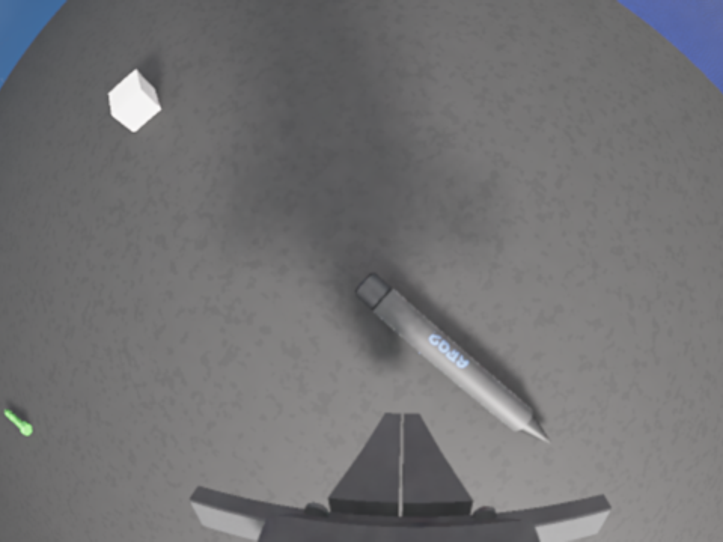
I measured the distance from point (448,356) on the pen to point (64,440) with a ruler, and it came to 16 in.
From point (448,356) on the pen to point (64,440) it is 16 in.
